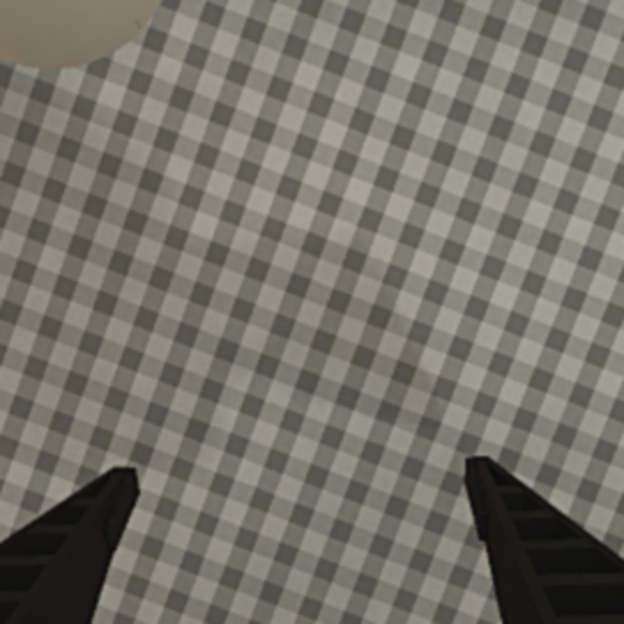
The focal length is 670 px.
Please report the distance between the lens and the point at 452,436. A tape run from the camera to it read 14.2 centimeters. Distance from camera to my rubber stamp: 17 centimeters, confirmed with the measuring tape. 14.2 centimeters
